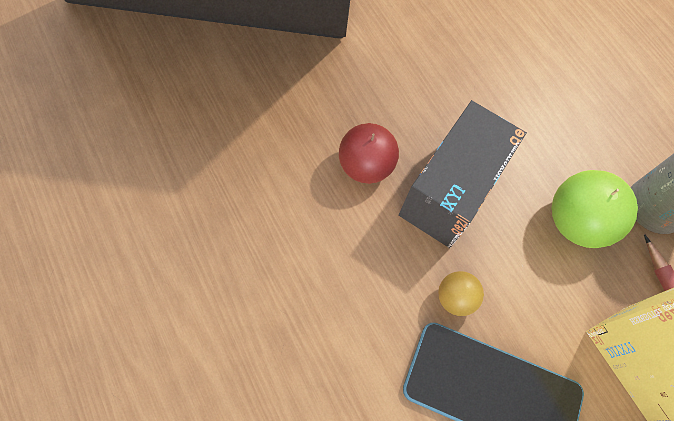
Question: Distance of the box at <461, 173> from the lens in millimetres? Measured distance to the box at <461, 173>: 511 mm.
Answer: 511 mm

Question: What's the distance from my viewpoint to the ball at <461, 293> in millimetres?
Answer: 501 mm

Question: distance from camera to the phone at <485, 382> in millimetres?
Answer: 504 mm

